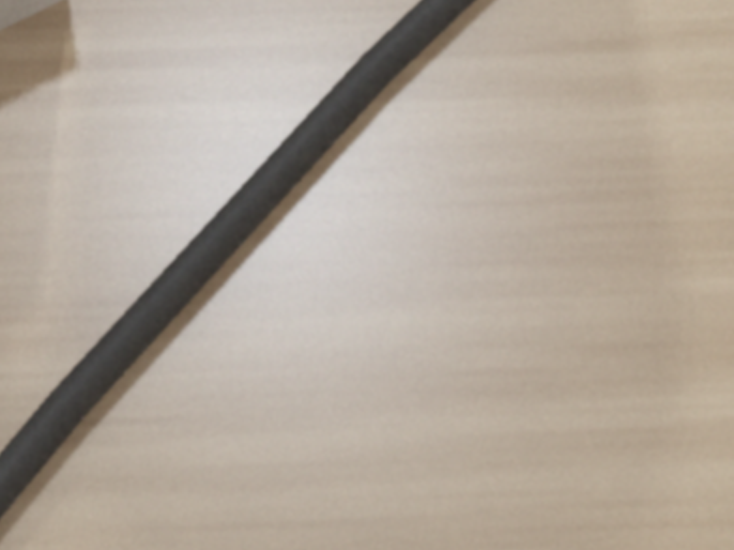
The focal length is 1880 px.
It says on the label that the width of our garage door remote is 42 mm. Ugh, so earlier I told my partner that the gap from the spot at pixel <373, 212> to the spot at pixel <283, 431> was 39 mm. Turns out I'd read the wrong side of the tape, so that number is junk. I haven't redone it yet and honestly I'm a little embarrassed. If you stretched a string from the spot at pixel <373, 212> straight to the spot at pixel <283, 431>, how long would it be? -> About 35 mm.
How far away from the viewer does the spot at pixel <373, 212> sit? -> The depth is 277 mm.
